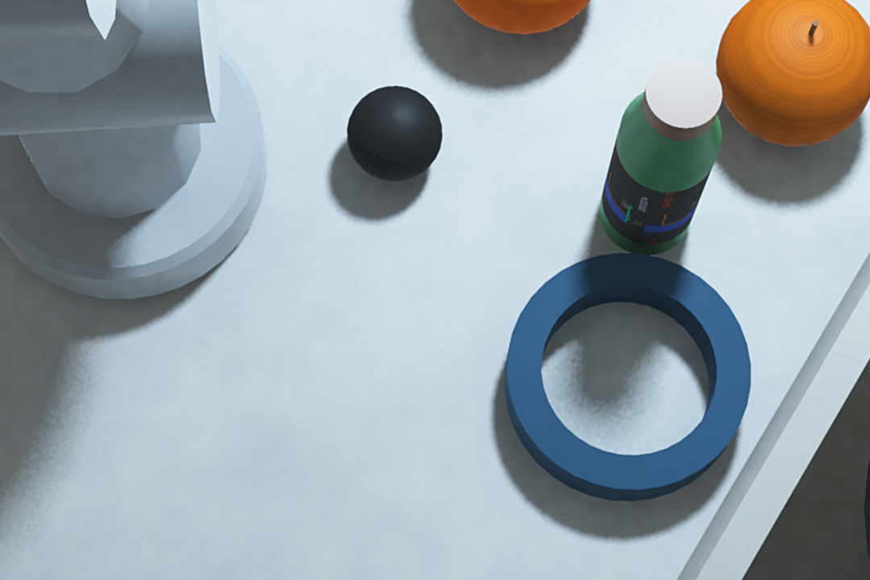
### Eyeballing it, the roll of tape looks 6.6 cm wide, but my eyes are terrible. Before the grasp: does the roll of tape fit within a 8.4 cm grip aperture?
no

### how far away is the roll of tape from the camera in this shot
roughly 86.1 cm

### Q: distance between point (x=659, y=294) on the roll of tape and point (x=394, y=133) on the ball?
roughly 13.6 cm

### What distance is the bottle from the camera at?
roughly 78.9 cm

